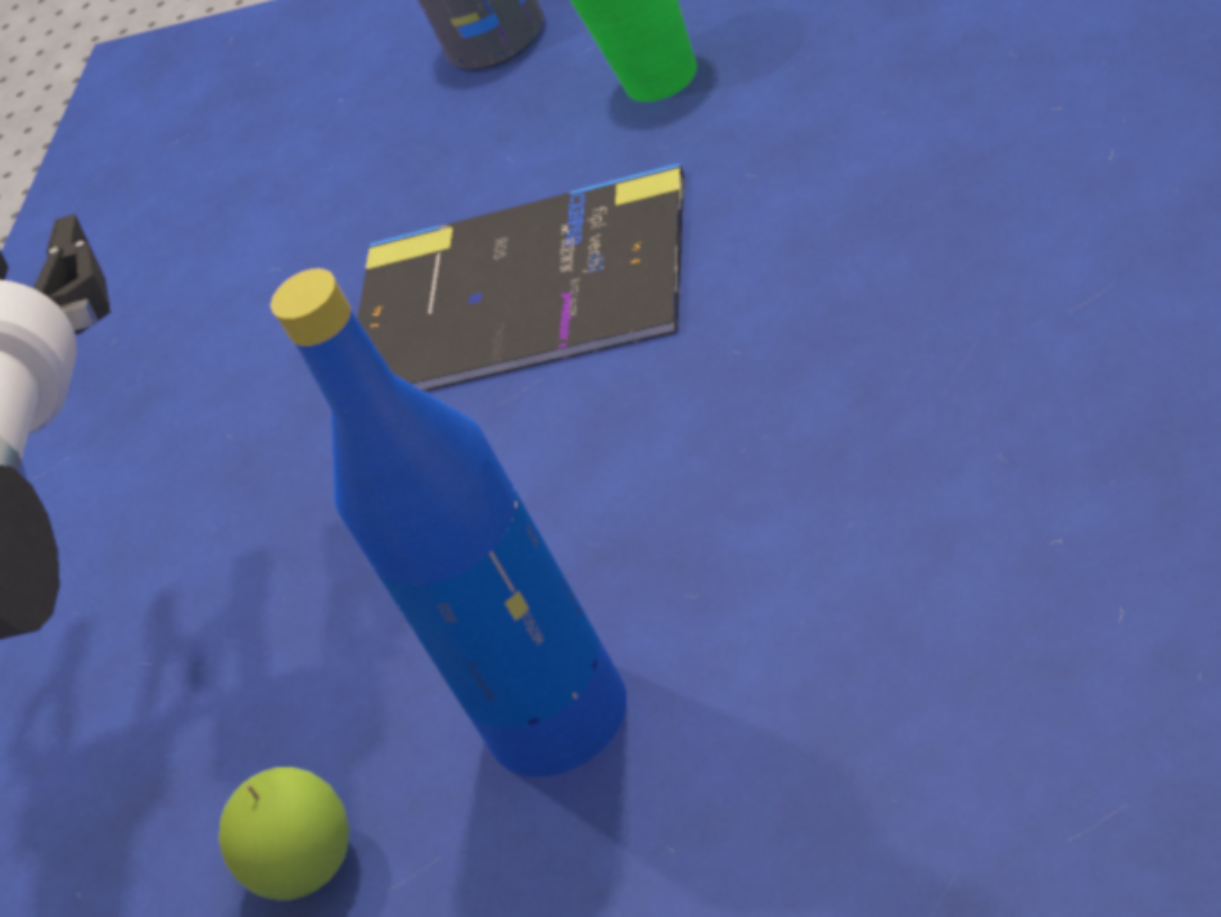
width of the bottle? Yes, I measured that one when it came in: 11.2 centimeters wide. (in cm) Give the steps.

Actual size ≈ 11.2 cm (your figure)
Answer: 11.2 cm
